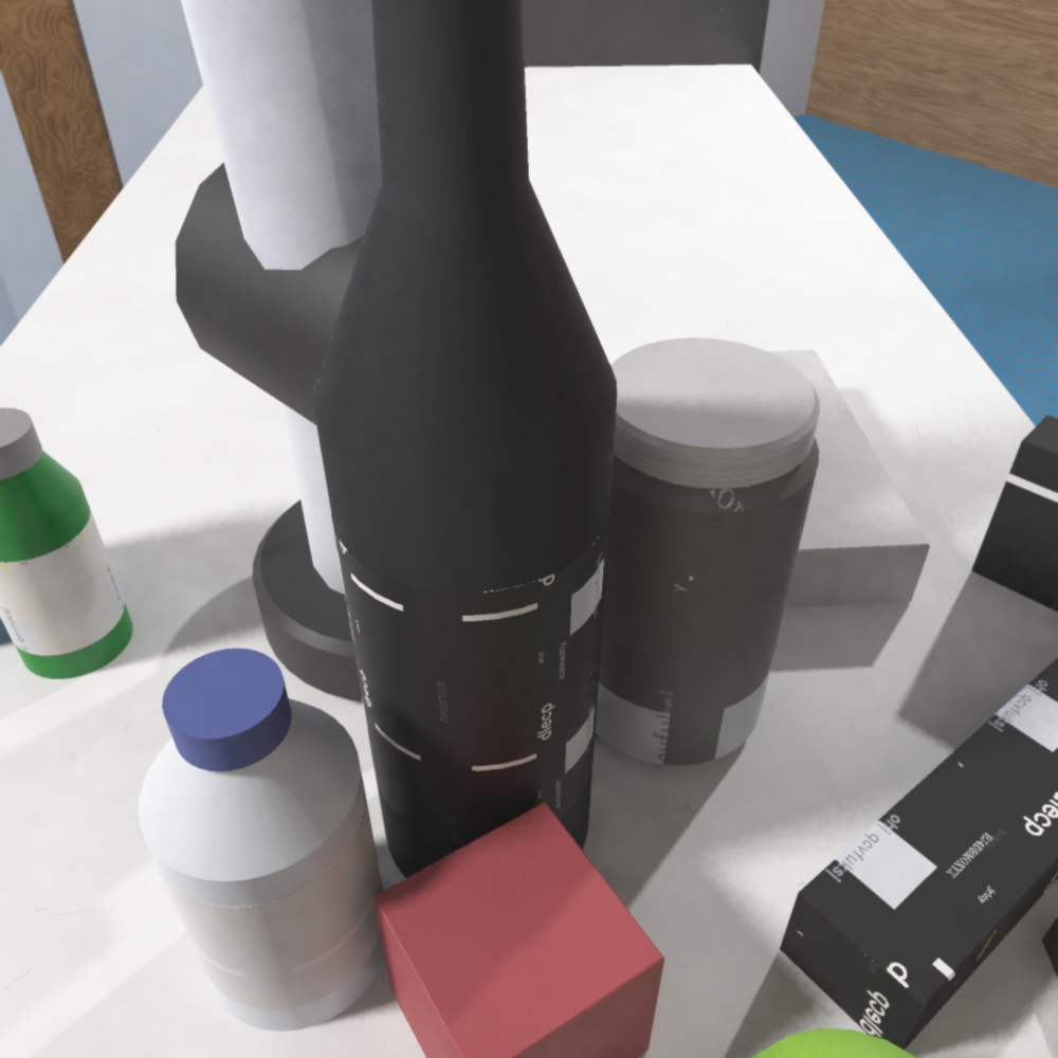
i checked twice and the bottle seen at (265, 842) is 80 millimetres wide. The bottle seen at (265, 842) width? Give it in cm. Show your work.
Real size = 8.0 cm, as given
There's nothing to calculate: the width is 8.0 cm.
